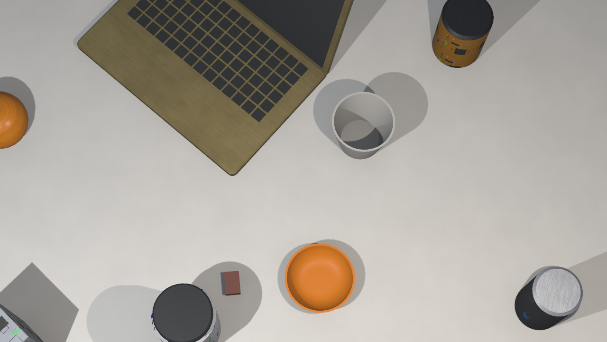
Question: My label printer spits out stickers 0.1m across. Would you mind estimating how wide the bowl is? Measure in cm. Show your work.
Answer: Depth ≈ 153.5 cm
Endpoints: (295, 302), (344, 253)
Apparent size = √((344 − 295)² + (302 − 253)²) = 69 px
Focal length ≈ 1100 px
Physical size = depth × apparent size ÷ focal length = 153.5 × 69 ÷ 1100 = 9.6 cm
